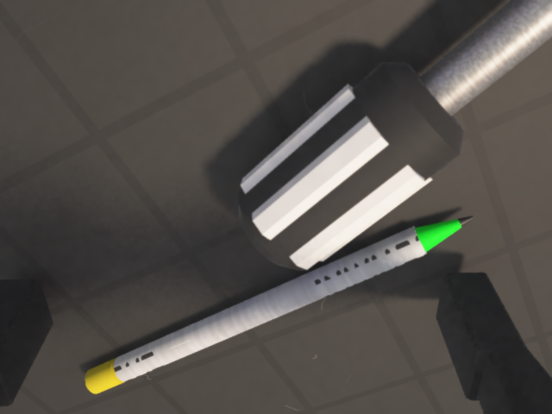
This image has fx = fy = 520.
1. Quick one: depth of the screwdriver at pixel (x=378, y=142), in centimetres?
9 centimetres
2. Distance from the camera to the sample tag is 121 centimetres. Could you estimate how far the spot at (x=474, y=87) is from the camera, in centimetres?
9 centimetres
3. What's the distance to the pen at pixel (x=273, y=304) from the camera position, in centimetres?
13 centimetres
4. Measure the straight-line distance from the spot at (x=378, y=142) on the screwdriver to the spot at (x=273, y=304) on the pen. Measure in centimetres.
6 centimetres
